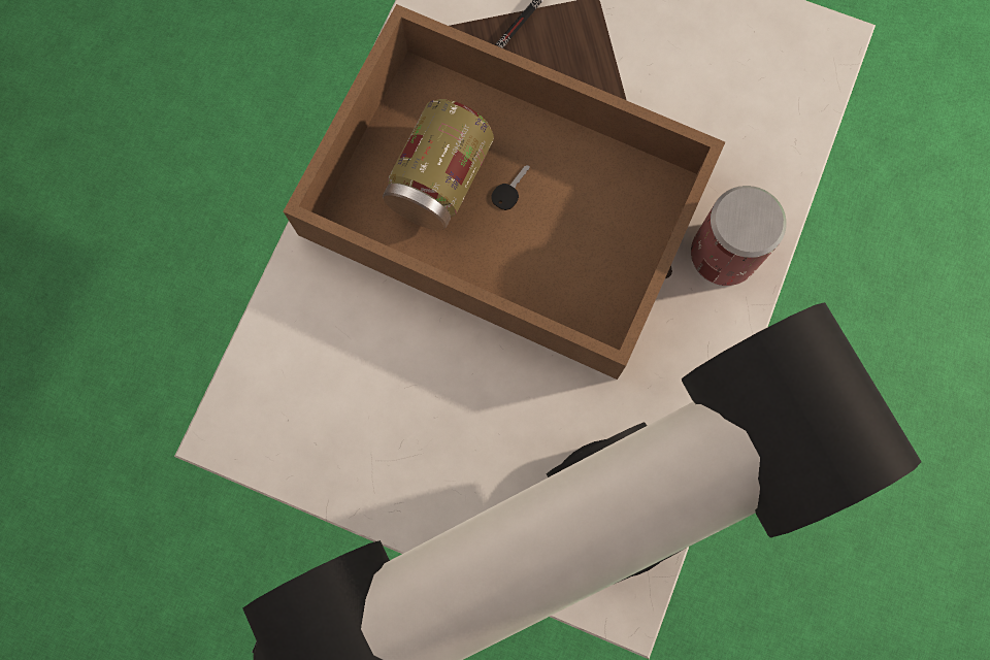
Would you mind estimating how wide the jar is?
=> ~7.9 cm
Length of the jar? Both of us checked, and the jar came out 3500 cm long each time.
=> I think there's been a mix-up: it looks like 13.4 cm, not 3500 cm.
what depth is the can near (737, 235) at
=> ~93.1 cm
